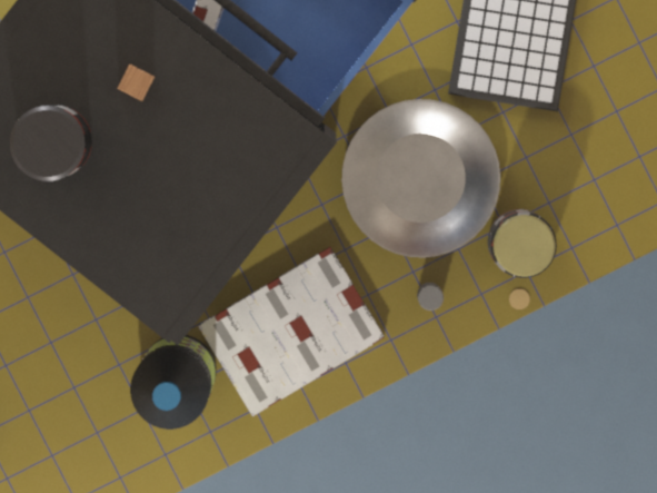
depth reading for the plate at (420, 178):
4 meters
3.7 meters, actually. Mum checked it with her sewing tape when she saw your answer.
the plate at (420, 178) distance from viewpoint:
3.7 meters
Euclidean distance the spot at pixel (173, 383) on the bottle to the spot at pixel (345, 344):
0.3 meters
